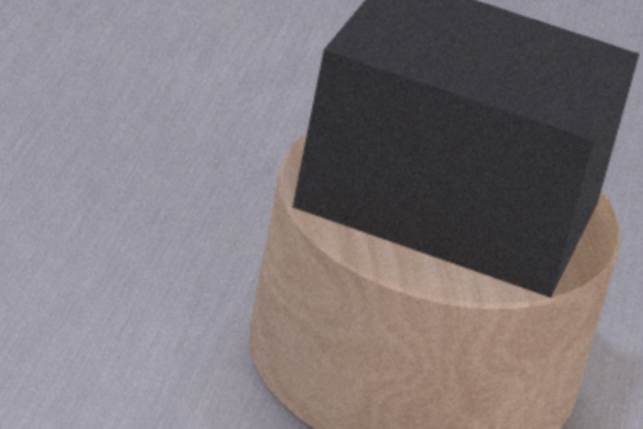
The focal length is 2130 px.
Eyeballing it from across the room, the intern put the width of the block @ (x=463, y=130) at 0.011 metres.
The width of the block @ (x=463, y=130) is 0.044 metres.
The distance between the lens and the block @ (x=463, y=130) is 0.291 metres.
